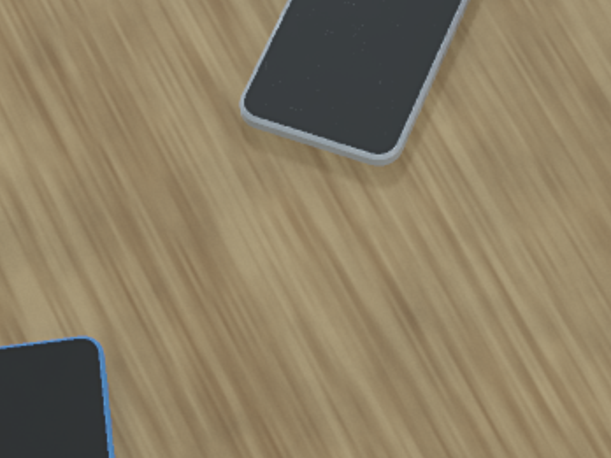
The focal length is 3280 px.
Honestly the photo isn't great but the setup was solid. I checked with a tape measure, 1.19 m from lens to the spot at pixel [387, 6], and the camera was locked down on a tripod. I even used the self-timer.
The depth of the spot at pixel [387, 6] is 1.19 m.
